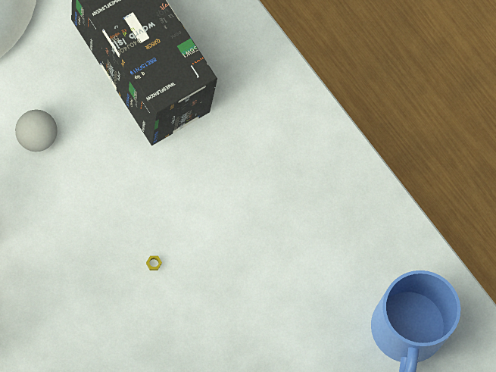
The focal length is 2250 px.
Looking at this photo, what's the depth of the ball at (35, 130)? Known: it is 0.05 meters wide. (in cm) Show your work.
Physical size = 5.0 cm (as stated)
Opposite edges: (21, 145), (50, 116)
Apparent size = √((50 - 21)² + (145 - 116)²) = 41 px
Distance from the camera = focal length × physical size / apparent size = 2250 × 5.0 / 41 = 274.4 cm
